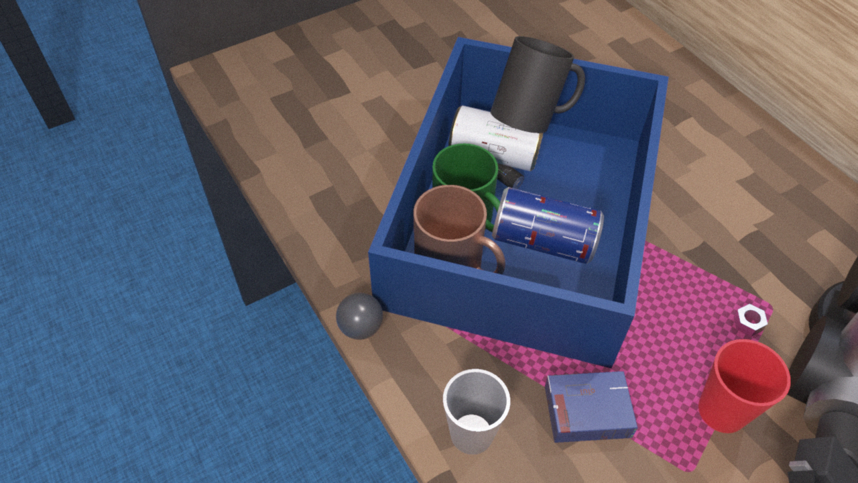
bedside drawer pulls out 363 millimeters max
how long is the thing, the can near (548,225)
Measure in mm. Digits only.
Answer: 121
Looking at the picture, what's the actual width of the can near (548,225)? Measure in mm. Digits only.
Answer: 63
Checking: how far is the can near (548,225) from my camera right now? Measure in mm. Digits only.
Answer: 872
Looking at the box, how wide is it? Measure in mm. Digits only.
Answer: 93
